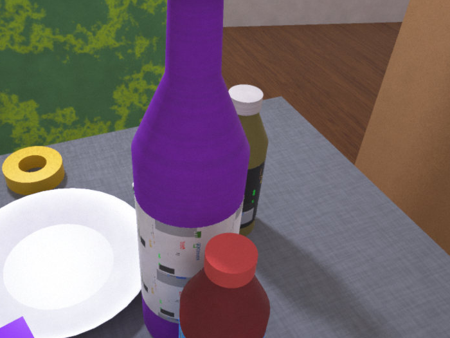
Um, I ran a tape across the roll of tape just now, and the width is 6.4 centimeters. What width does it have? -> 6.4 centimeters
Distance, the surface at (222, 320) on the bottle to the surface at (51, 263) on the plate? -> roughly 23.6 centimeters
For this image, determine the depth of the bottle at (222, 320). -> roughly 26.7 centimeters
